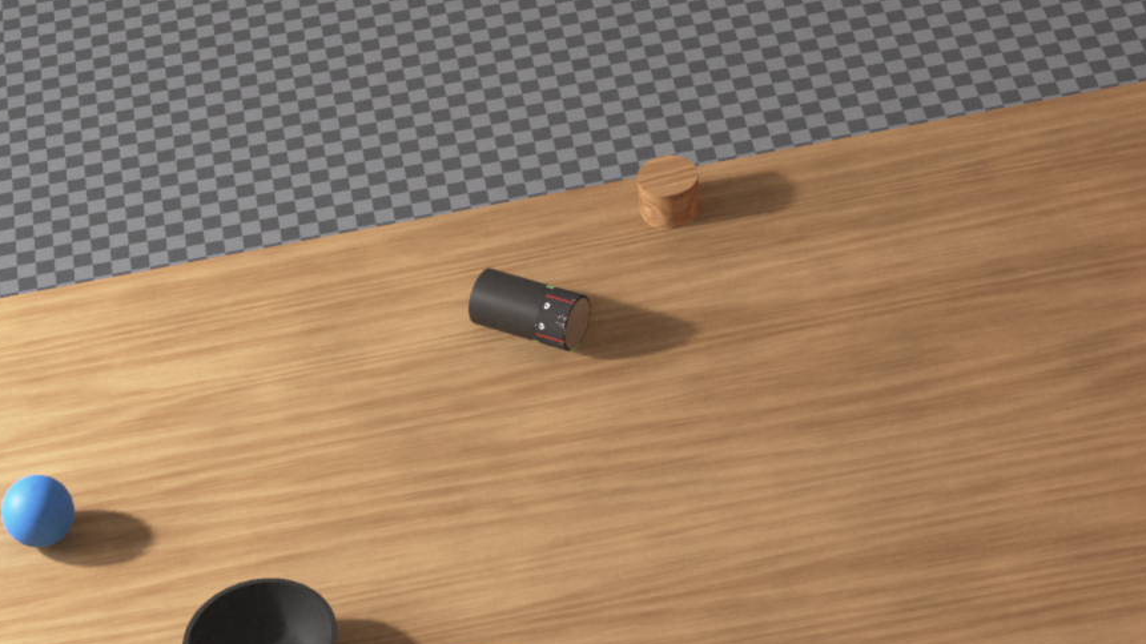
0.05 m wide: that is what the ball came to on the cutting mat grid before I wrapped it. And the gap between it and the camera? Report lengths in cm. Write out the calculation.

True span: about 5.0 cm (your figure)
Edge pixels: (1, 510), (73, 510)
Span in the image = 73 - 1 = 72 px
Focal length: about 3030 px
Distance from the camera = focal length * true span / span in the image = 3030 * 5.0 / 72 = 210.4 cm
